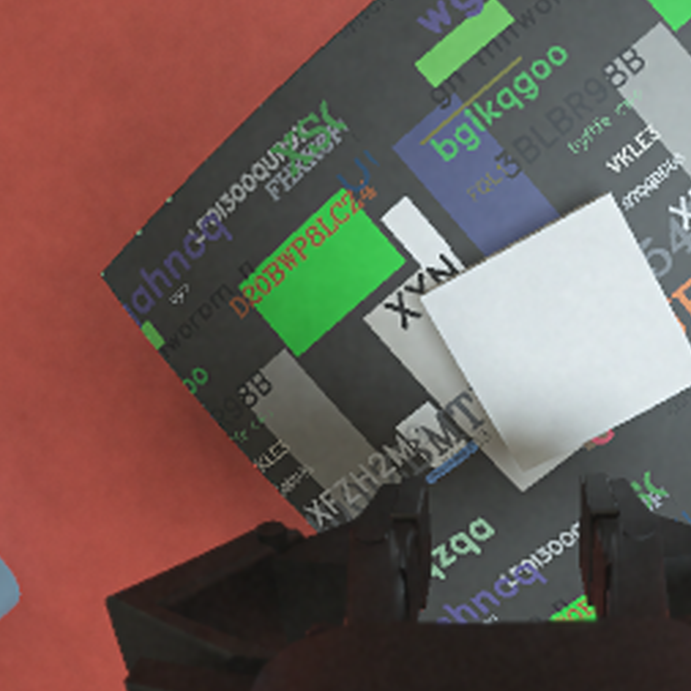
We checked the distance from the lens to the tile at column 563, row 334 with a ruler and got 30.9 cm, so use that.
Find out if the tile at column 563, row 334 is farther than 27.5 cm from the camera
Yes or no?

Yes

